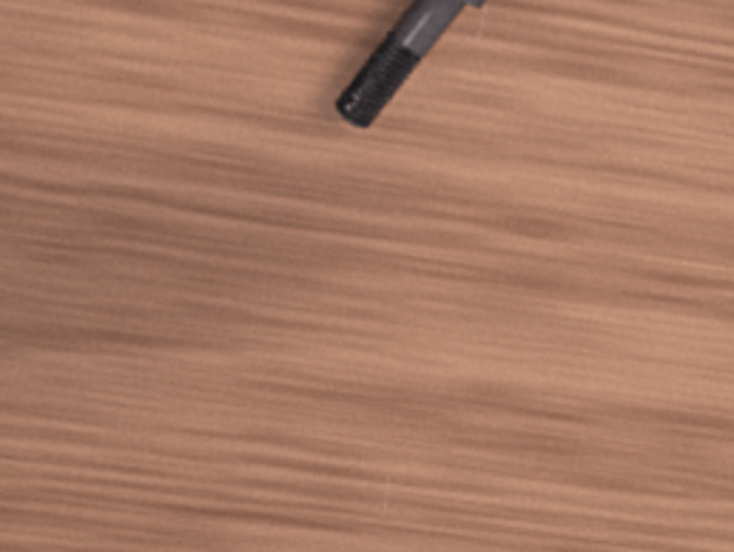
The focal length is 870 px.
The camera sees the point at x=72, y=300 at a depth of 24.2 cm.
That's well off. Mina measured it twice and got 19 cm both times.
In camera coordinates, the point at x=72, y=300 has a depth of 19 cm.
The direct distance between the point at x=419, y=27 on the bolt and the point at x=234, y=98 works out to 4 cm.
